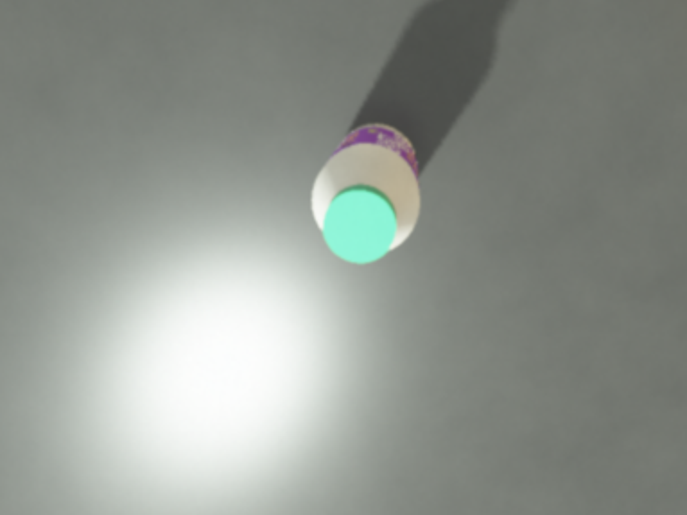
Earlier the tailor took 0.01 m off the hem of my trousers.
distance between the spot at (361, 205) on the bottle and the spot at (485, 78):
0.162 m
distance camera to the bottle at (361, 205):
0.245 m
